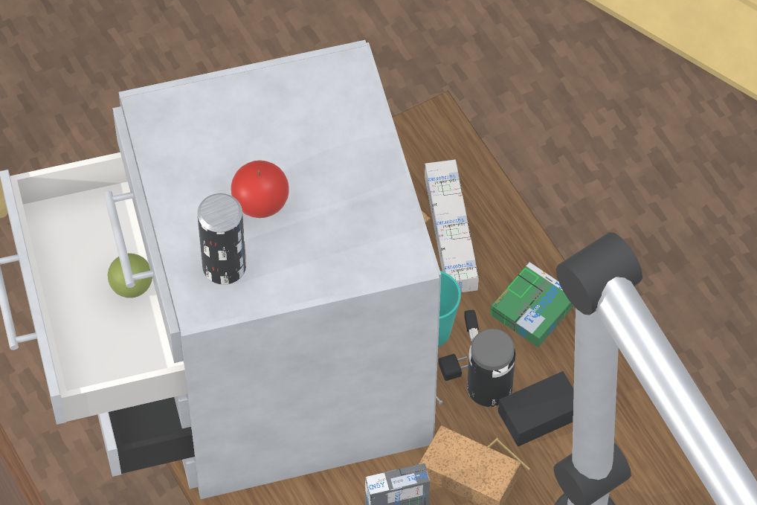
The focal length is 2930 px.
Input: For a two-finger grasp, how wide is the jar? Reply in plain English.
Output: The jar: about 6 centimetres.
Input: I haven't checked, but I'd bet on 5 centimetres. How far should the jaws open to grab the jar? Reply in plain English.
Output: Approximately 6 centimetres.
